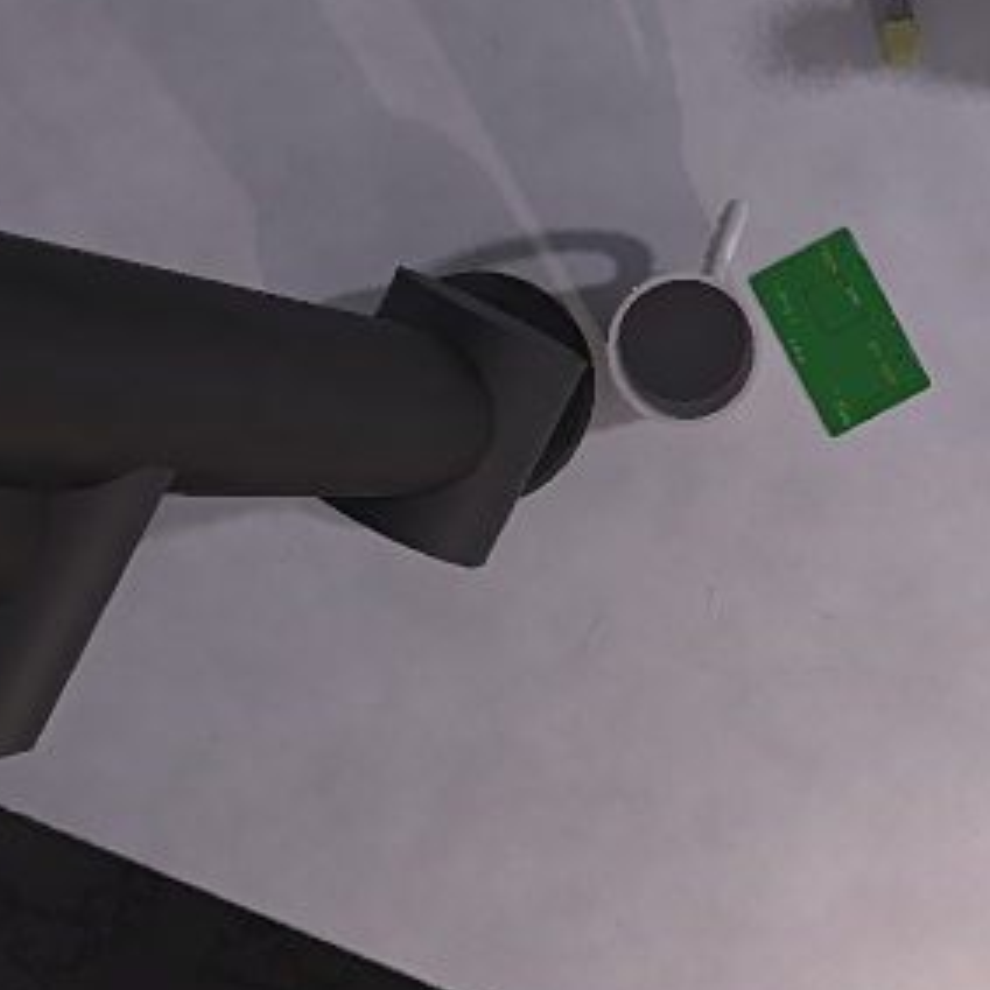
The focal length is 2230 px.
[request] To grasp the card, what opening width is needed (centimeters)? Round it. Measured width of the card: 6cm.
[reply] 6cm
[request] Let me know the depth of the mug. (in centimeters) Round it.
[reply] roughly 119cm
